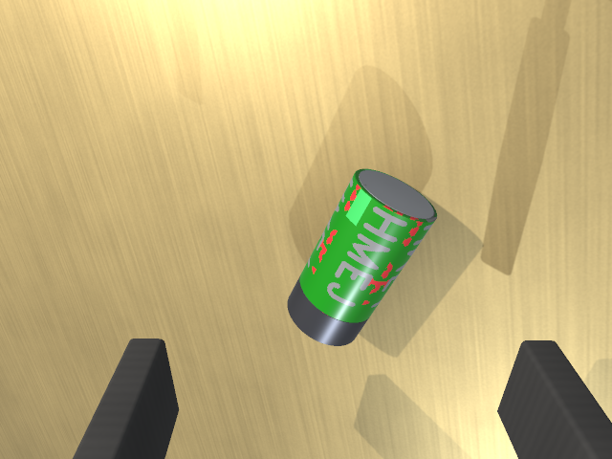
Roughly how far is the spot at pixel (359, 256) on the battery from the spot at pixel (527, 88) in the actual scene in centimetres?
roughly 6.2 centimetres
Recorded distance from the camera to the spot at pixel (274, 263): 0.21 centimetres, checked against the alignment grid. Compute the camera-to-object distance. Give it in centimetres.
It looks closer to 16.1 centimetres, so I'd double-check that 0.21 centimetres.
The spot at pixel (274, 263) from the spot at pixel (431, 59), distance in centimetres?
roughly 8.6 centimetres
